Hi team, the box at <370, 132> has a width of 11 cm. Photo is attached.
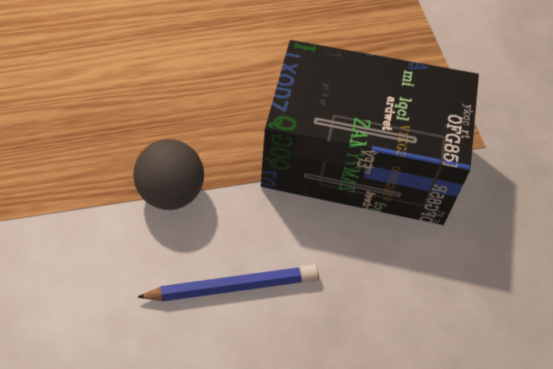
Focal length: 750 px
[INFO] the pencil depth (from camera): 42 cm
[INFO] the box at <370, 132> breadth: 11 cm
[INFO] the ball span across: 4 cm
